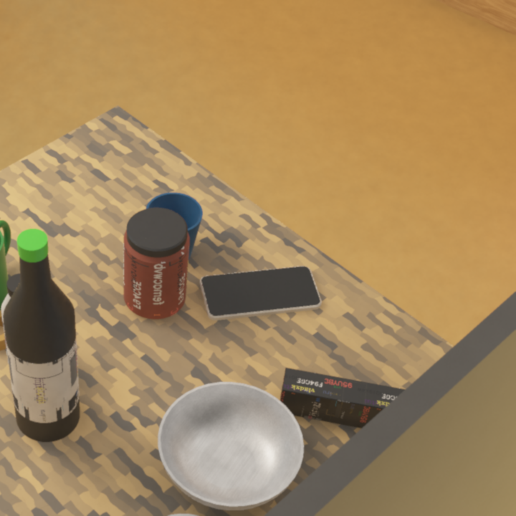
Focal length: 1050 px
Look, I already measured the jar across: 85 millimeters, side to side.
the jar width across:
85 millimeters.
